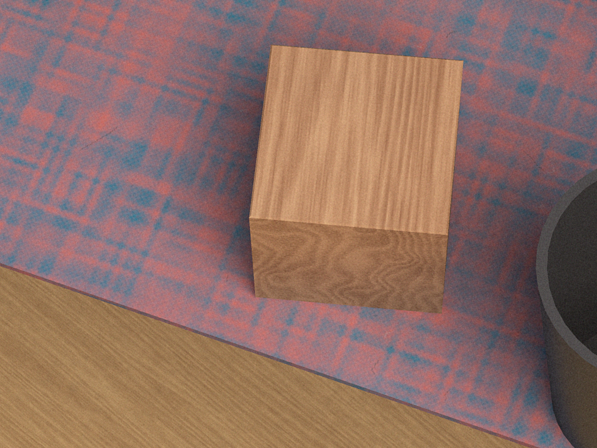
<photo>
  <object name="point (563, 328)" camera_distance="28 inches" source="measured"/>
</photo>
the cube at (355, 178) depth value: 30.3 inches
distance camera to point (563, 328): 28 inches
